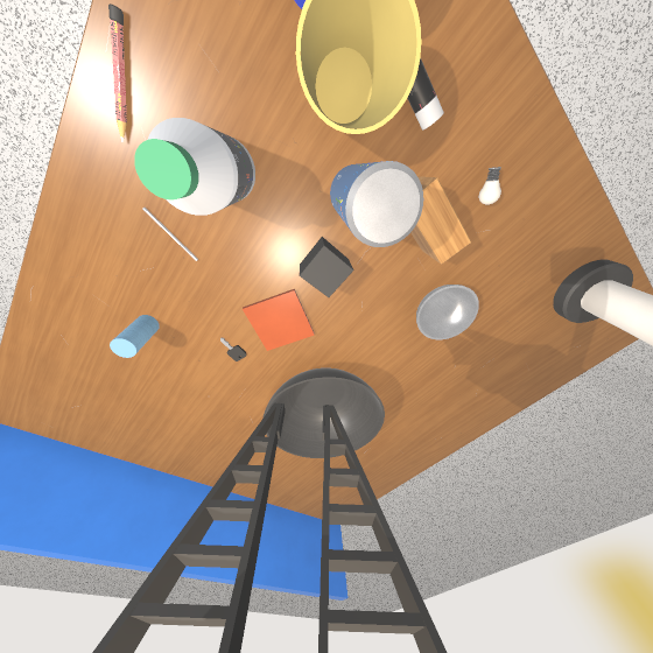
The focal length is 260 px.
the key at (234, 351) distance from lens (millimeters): 380
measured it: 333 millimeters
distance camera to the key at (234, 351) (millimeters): 333
